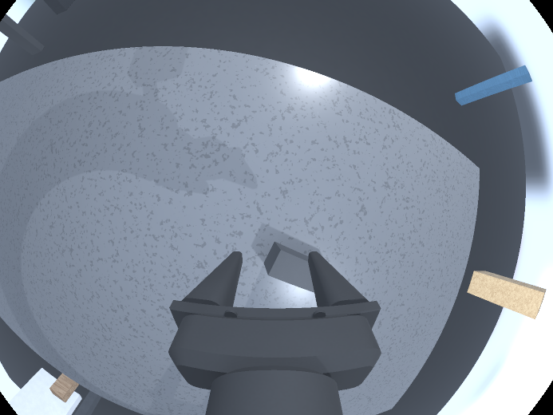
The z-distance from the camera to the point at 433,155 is 25.8 centimetres.
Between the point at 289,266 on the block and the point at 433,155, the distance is 29 centimetres.
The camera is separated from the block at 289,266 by 18.5 centimetres.
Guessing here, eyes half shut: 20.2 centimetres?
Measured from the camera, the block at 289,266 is 18.5 centimetres away.
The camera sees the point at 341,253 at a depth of 23.4 centimetres.
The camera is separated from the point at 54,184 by 16.5 centimetres.
